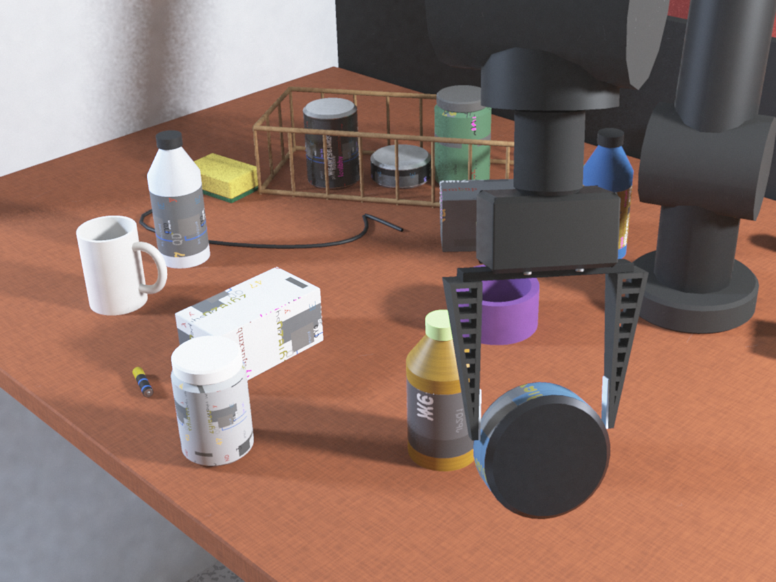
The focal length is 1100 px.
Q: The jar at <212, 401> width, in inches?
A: Around 2.5 inches
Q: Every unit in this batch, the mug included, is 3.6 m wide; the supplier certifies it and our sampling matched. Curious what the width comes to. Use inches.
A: Roughly 3.6 inches. The 3.6 m figure must have the wrong number or unit.
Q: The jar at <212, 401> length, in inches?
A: Around 4.7 inches
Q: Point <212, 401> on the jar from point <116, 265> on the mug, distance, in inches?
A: Around 12.5 inches
